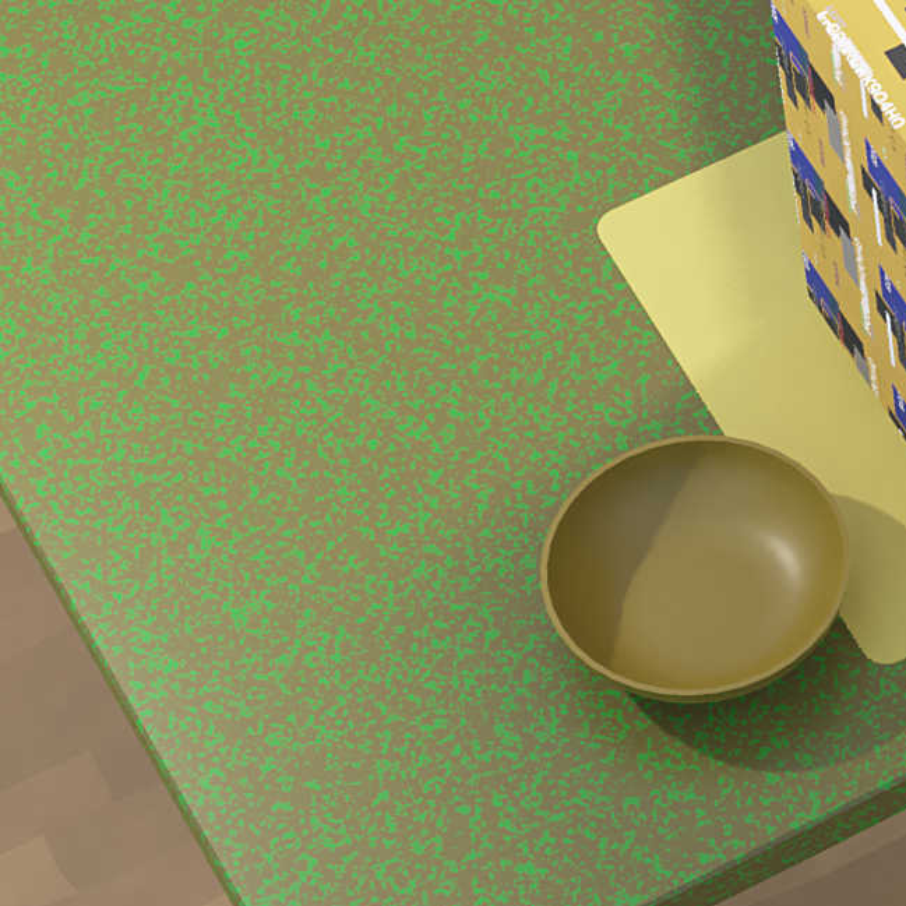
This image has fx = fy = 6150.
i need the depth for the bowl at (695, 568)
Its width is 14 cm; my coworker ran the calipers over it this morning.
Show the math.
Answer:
Real size ≈ 14.0 cm (given)
Opposite edges: (545, 606), (846, 531)
Size in the image = √((846 − 545)² + (606 − 531)²) = 310 px
Distance from the camera = focal length × real size ÷ size in the image = 6150 × 14.0 ÷ 310 = 277.7 cm
